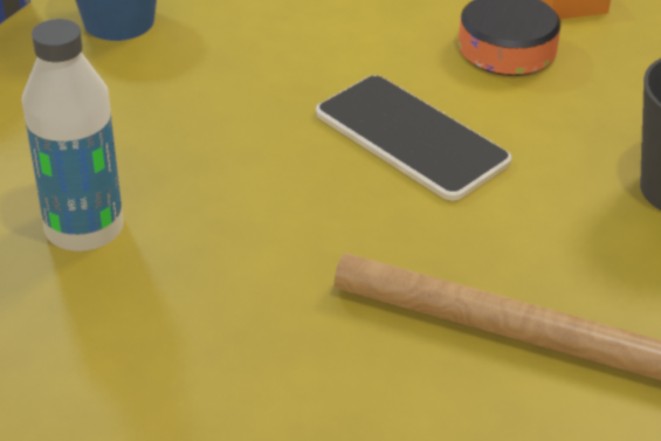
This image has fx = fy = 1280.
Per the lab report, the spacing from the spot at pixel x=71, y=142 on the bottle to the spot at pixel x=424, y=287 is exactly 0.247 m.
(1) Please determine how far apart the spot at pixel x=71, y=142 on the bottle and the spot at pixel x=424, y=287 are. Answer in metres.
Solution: I get 0.247 m.
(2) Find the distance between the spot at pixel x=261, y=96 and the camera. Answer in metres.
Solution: It's 1.034 m away.
